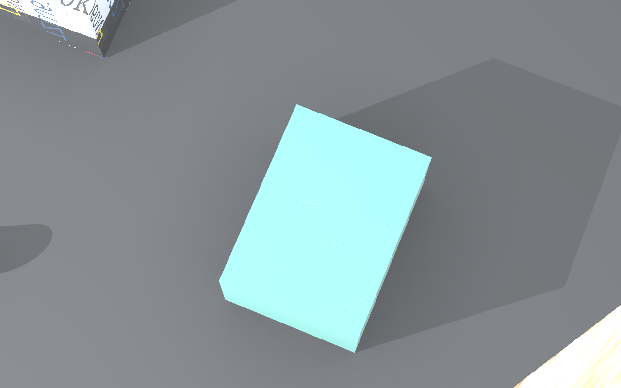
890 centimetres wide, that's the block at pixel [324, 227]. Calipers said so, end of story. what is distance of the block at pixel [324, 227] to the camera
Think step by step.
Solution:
890 centimetres can't be right, so I'll go by the picture.
Actual size ≈ 4.9 cm
Endpoints: (254, 199), (394, 255)
Size in pixels = √((394 − 254)² + (255 − 199)²) = 151 px
Focal length ≈ 1310 px
Depth = focal length × actual size ÷ size in pixels = 1310 × 4.9 ÷ 151 = 42.5 cm
